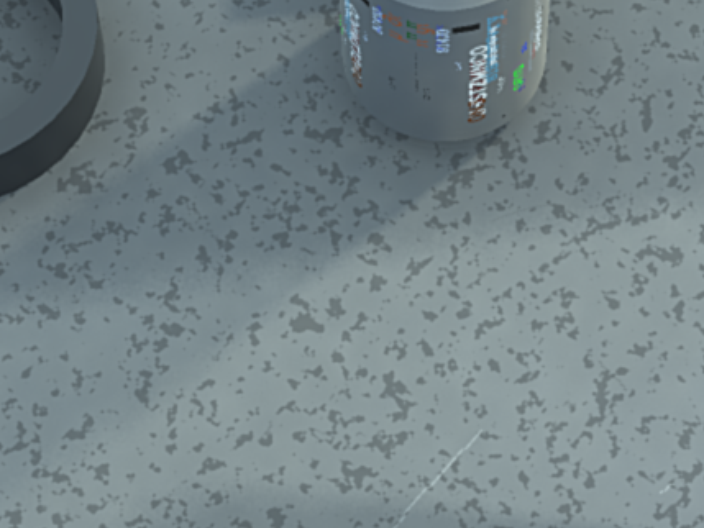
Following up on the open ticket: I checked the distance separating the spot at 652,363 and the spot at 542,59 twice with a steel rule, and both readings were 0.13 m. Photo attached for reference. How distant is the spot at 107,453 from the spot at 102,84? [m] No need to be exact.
It comes to 0.16 m.
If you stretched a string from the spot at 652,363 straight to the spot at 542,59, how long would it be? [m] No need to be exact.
Straight line: 0.13 m.
